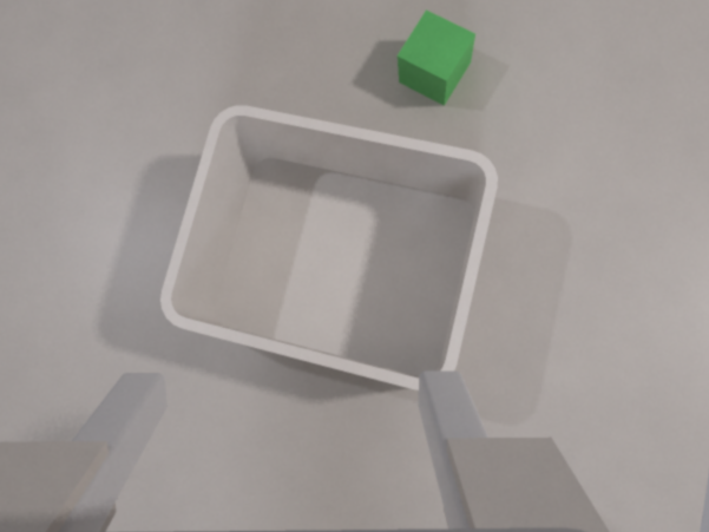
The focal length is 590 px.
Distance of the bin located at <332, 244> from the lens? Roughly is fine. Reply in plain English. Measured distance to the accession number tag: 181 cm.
Depth: 38 cm.

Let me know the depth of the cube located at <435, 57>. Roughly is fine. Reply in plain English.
That's 36 cm.

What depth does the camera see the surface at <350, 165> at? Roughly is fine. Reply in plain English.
Its depth is about 37 cm.

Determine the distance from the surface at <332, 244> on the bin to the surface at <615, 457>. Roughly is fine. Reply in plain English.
Around 21 cm.

